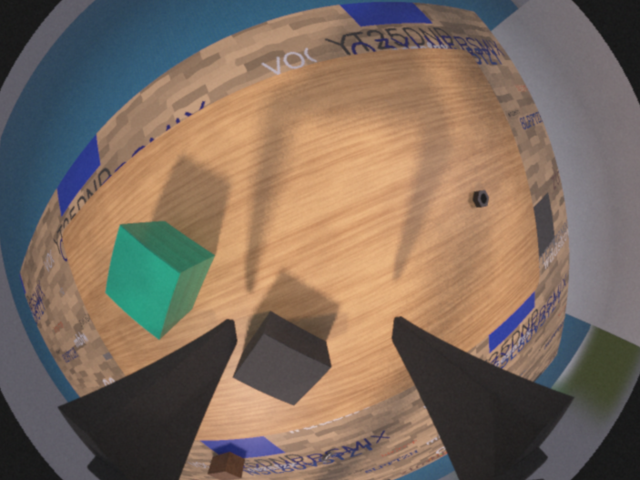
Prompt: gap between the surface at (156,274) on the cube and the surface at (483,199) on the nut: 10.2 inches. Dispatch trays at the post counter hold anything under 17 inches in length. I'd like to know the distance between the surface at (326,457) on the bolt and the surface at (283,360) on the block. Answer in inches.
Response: 8.4 inches

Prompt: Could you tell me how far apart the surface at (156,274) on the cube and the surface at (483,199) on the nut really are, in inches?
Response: 10.2 inches

